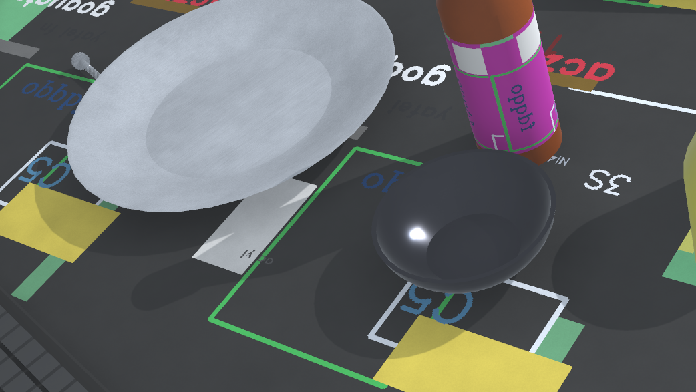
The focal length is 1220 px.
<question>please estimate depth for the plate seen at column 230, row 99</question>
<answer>93.2 centimetres</answer>
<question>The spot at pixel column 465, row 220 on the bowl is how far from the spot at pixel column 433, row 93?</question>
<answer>14.2 centimetres</answer>
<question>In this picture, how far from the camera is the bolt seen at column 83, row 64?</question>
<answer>101.9 centimetres</answer>
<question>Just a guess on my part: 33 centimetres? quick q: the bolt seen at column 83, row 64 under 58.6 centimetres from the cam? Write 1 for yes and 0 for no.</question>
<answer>0</answer>
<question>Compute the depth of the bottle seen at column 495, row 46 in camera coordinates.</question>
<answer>72 centimetres</answer>
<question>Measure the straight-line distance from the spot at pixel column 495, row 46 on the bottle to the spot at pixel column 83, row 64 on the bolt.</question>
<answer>43 centimetres</answer>
